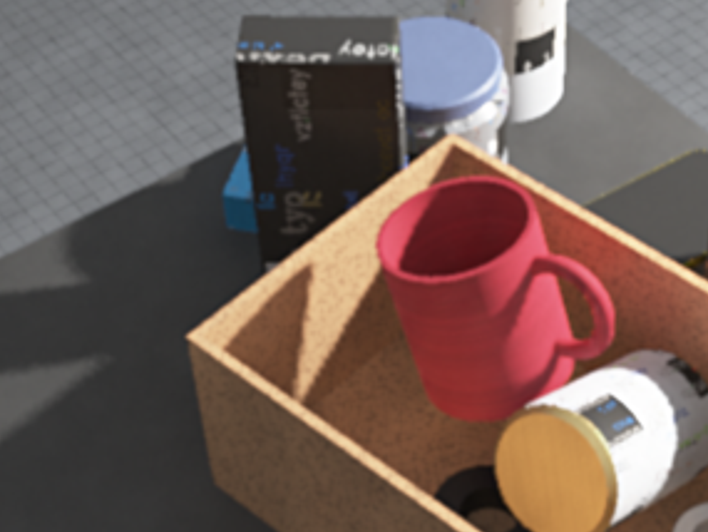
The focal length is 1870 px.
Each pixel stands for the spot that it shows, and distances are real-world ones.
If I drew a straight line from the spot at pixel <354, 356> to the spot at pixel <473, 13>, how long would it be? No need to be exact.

Just about 24 centimeters.

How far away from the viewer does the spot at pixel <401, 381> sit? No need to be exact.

I'd say 107 centimeters.

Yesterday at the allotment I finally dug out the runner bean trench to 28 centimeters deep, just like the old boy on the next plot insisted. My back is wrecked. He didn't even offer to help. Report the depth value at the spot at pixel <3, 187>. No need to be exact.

Maybe 255 centimeters.

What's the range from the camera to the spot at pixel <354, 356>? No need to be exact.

Roughly 106 centimeters from the viewpoint.

